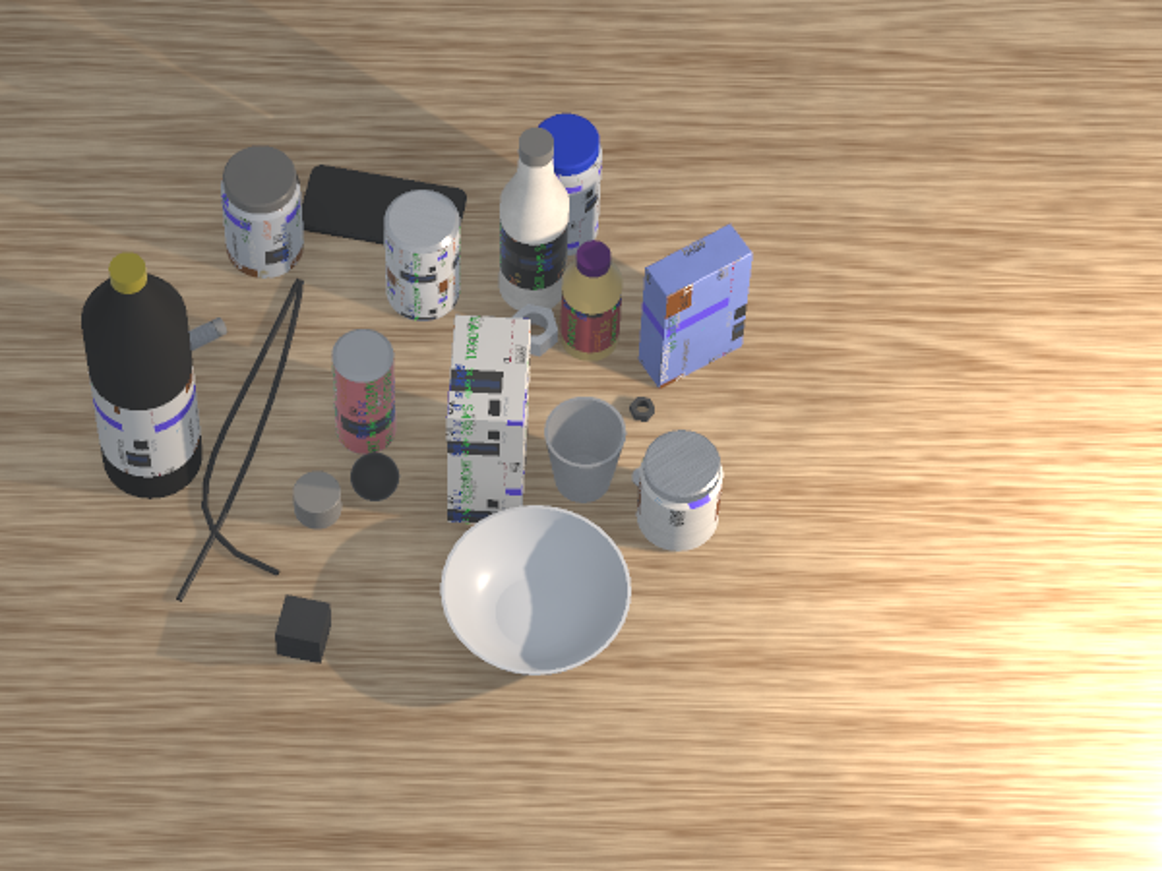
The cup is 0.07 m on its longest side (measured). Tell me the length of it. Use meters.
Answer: 0.07 m.
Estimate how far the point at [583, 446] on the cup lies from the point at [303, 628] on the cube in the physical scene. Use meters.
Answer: 0.24 m.
